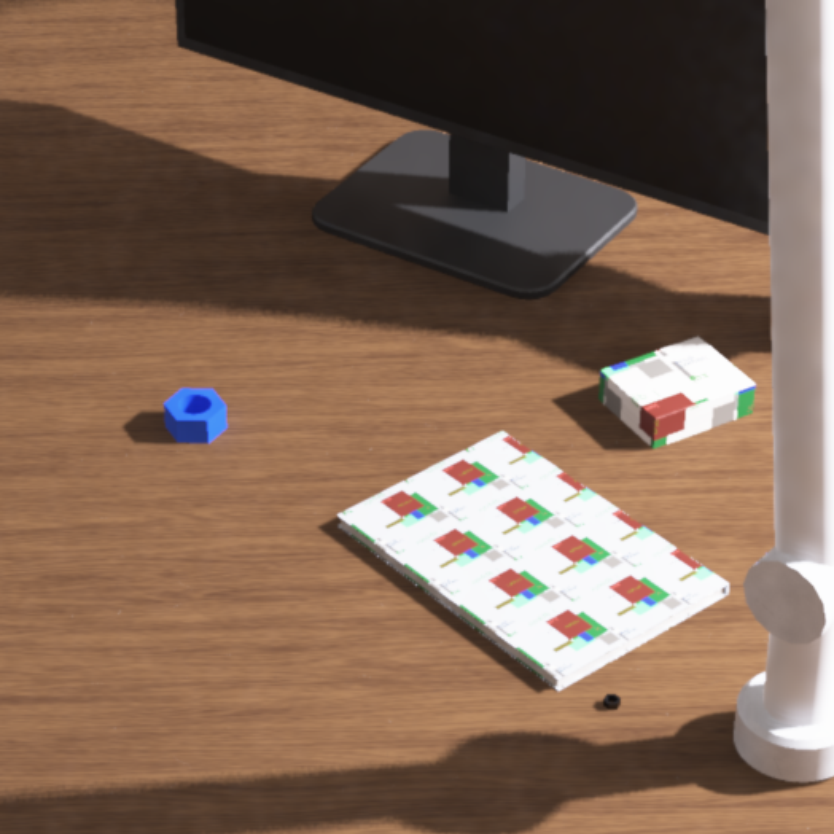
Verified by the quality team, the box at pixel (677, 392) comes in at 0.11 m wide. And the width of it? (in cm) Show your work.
Physical size = 11.0 cm (your figure)
There's nothing to calculate: the width is 11.0 cm.
